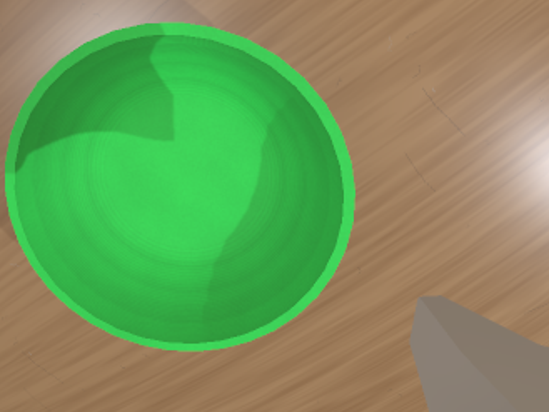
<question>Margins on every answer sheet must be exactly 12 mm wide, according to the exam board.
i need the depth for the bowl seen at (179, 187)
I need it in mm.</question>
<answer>166 mm</answer>
